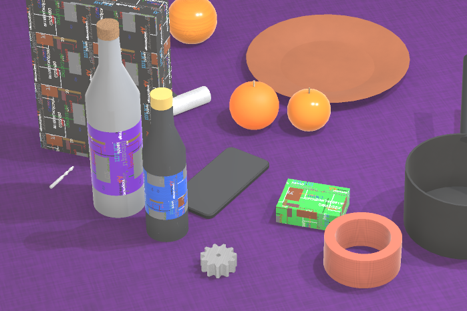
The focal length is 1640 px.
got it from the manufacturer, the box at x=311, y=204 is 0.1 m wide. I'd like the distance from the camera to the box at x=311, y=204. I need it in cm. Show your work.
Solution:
Physical span ≈ 10.0 cm (from the question)
Edge pixels: (278, 199), (346, 210)
Span in the image = √((346 - 278)² + (210 - 199)²) = 69 px
Distance from the camera = focal length · physical span / span in the image = 1640 · 10.0 / 69 = 237.7 cm
